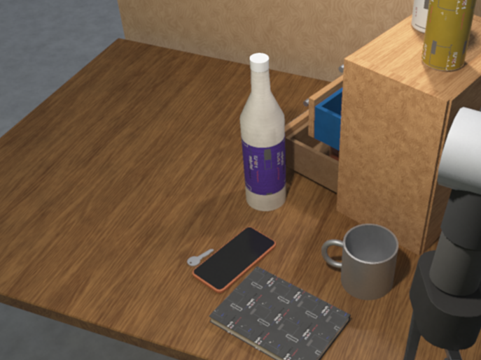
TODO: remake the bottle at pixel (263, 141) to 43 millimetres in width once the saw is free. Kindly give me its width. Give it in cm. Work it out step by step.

Distance from the camera ≈ 110.8 cm
Opposite edges: (240, 133), (284, 130)
Size in pixels = √((284 − 240)² + (133 − 130)²) = 44 px
Focal length ≈ 650 px
Real size = distance from the camera × size in pixels / focal length = 110.8 × 44 / 650 = 7.5 cm
